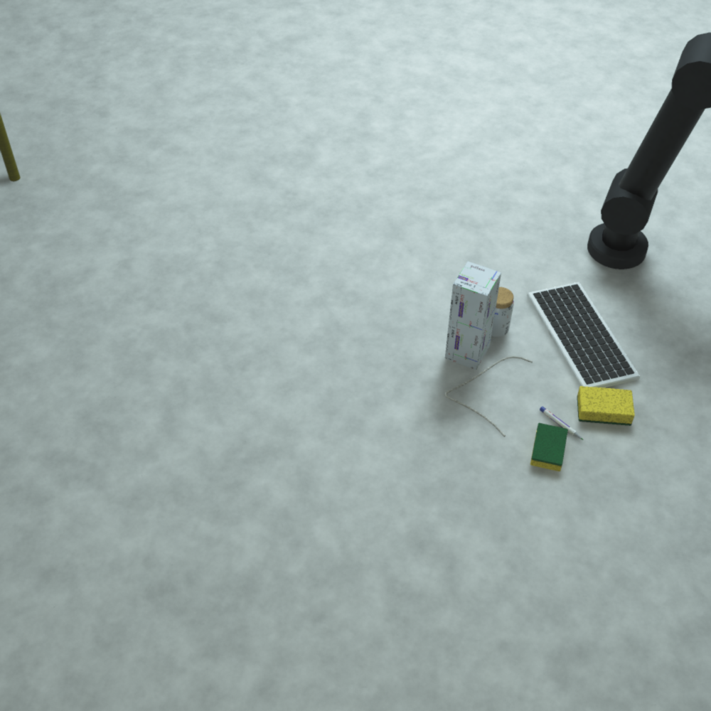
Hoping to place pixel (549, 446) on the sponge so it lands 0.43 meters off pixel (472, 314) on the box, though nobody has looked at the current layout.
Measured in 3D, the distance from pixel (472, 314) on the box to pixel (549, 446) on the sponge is 0.31 meters.
